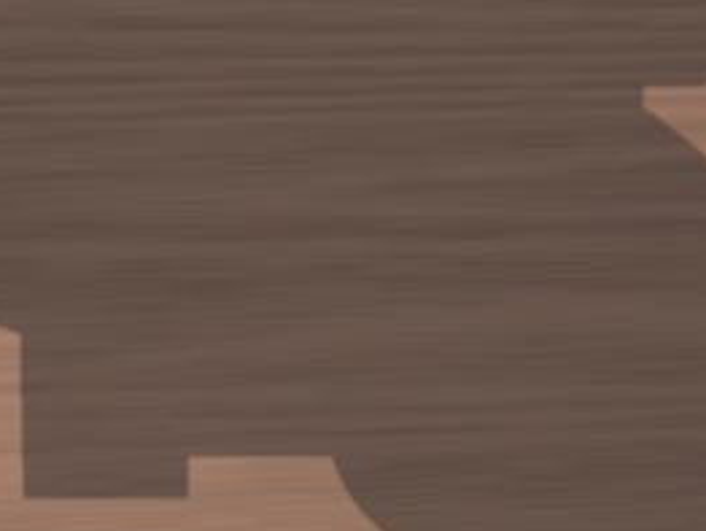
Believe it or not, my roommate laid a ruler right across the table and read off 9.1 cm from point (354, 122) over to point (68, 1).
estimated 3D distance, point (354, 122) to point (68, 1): 9.1 cm.
